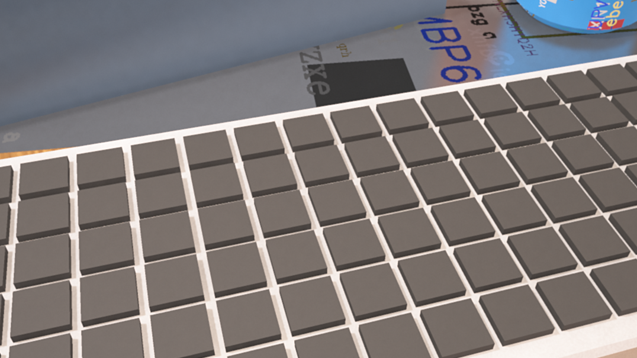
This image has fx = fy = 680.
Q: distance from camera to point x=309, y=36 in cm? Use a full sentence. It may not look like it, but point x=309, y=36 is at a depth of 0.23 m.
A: Measured from the camera, point x=309, y=36 is 23 cm away.
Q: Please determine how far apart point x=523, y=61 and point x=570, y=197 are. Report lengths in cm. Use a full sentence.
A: A straight line from point x=523, y=61 to point x=570, y=197 would be 7.7 cm long.
